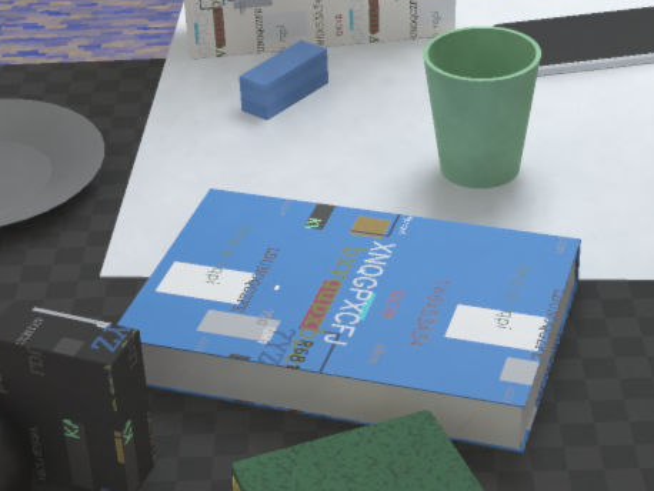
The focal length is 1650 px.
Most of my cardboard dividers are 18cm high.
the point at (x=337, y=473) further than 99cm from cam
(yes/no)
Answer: No
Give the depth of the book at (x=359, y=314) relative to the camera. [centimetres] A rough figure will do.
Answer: 90
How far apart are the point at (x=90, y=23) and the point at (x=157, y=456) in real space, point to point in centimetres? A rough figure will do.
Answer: 226
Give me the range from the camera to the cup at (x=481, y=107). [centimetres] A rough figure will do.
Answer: 102
